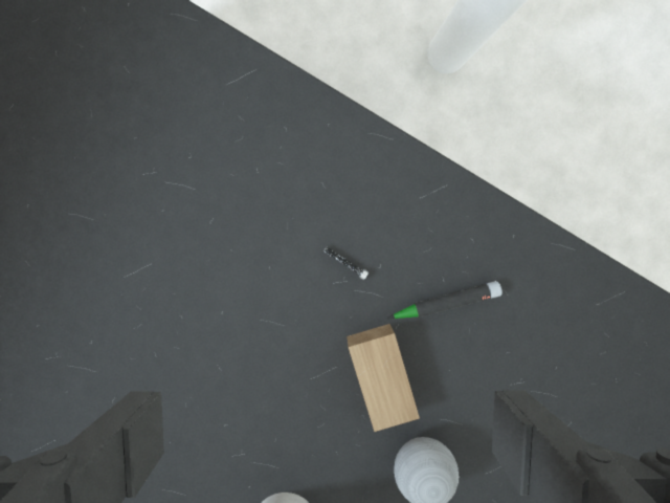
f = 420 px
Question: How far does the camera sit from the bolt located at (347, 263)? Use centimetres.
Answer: 38cm, roughly.

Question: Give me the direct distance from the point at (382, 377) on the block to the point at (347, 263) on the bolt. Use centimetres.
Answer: Approximately 10cm.

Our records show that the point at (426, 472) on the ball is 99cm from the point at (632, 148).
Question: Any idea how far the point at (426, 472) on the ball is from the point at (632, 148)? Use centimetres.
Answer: 99cm

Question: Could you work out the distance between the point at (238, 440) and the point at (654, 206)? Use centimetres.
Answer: 109cm

